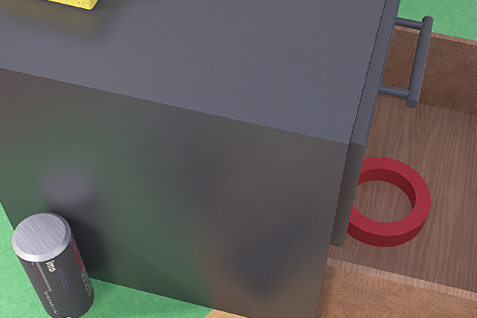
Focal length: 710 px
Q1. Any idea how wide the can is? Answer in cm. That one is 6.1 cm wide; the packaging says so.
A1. 6.1 cm

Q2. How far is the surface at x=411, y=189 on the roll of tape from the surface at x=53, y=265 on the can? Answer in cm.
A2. 48.2 cm

